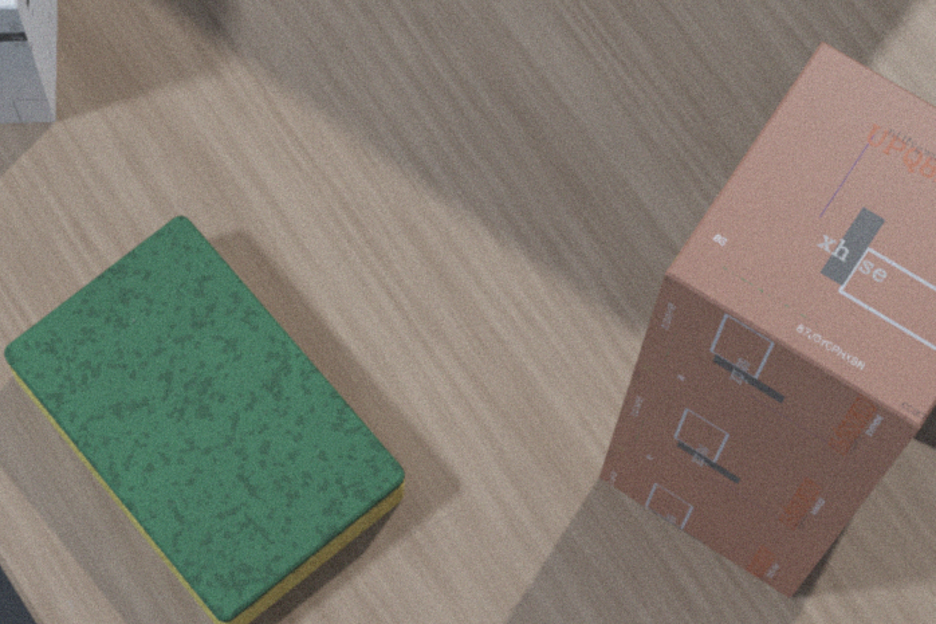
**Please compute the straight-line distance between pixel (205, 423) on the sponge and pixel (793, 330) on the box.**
226 millimetres.

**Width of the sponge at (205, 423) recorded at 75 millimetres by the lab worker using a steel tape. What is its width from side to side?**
75 millimetres.

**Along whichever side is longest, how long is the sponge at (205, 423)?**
116 millimetres.

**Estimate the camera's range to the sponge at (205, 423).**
744 millimetres.

